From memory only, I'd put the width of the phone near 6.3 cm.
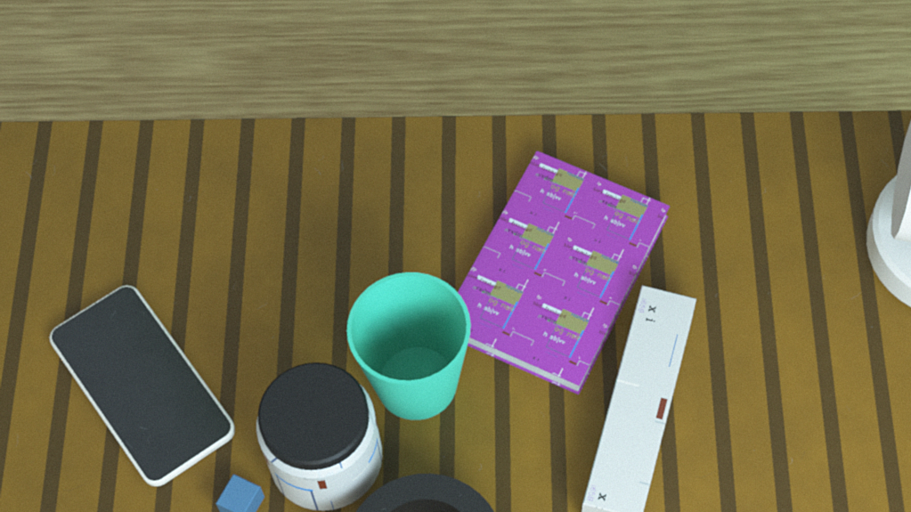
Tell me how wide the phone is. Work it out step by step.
Distance: about 127.6 cm
Opposite edges: (98, 413), (184, 355)
Size in the image = sqrt((184 - 98)^2 + (413 - 355)^2) = 104 px
Focal length: about 1650 px
True size = distance * size in the image / focal length = 127.6 * 104 / 1650 = 8.0 cm
